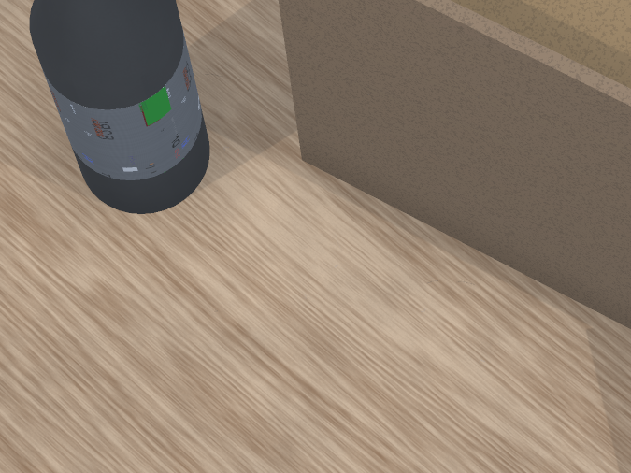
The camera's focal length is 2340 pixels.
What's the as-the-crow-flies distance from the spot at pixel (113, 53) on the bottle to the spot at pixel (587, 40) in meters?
About 0.188 metres, straight-line.

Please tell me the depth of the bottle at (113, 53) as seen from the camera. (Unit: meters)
The bottle at (113, 53) sits about 0.922 metres away.

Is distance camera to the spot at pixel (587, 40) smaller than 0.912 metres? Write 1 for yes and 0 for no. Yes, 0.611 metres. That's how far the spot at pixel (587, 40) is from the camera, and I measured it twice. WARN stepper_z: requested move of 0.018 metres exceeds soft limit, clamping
1.

